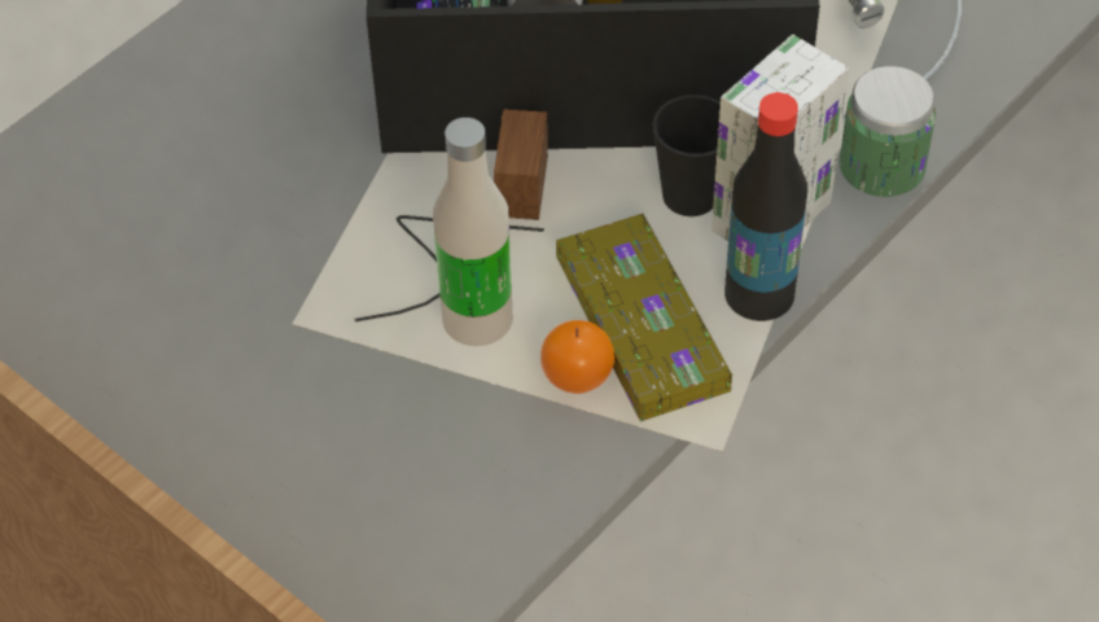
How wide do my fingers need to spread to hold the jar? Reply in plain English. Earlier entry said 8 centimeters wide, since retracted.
7 centimeters
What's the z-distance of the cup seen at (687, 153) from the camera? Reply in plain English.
179 centimeters from the camera.
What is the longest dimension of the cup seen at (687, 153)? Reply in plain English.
My estimate is 10 centimeters.
